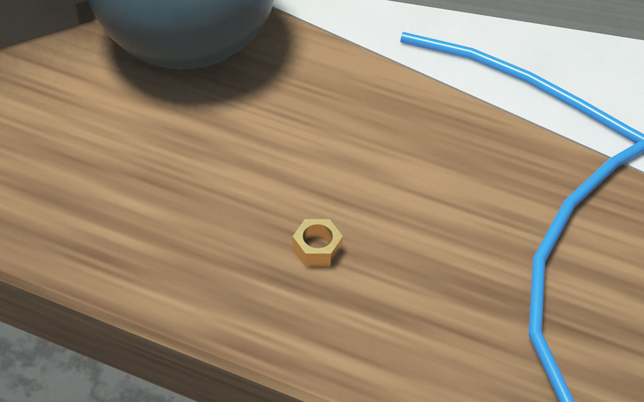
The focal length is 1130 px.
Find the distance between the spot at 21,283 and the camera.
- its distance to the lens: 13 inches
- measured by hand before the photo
13 inches
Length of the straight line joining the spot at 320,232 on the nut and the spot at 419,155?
1.9 inches
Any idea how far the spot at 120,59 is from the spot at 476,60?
4.8 inches
